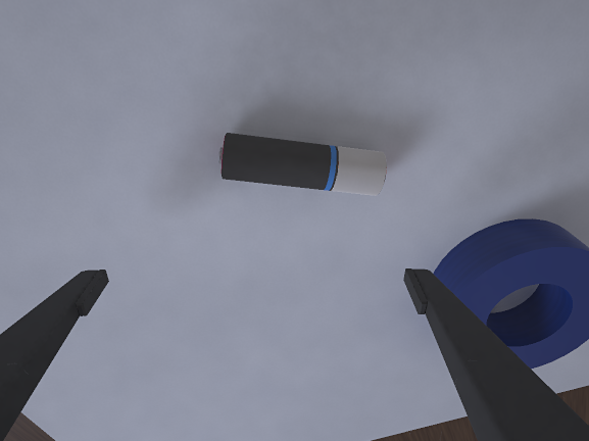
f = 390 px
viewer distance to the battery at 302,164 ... 115 millimetres
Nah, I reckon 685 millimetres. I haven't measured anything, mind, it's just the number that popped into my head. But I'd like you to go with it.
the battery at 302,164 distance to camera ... 115 millimetres
